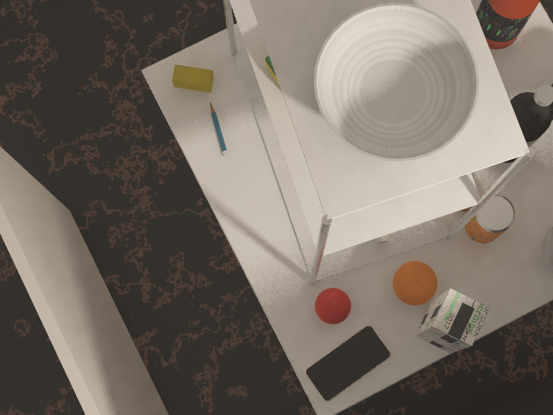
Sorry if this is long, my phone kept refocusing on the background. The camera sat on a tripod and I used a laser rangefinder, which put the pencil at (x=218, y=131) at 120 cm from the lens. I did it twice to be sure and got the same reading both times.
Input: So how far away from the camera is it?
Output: 120 cm, going by the figure you gave.
